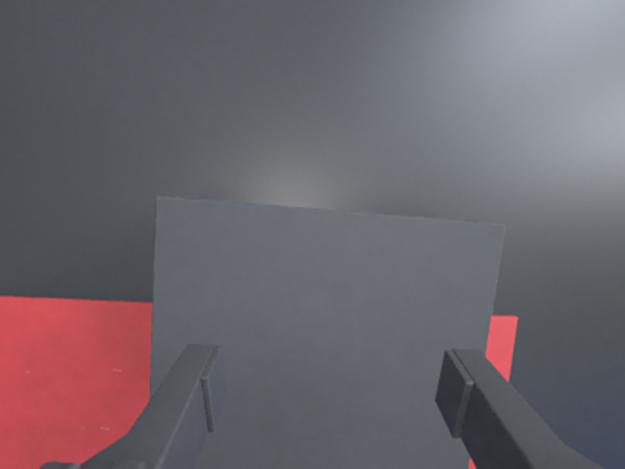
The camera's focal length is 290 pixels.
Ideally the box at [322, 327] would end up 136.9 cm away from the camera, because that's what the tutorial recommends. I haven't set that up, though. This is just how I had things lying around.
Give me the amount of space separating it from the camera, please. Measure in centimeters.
12.9 cm
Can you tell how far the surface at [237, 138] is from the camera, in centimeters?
16.8 cm
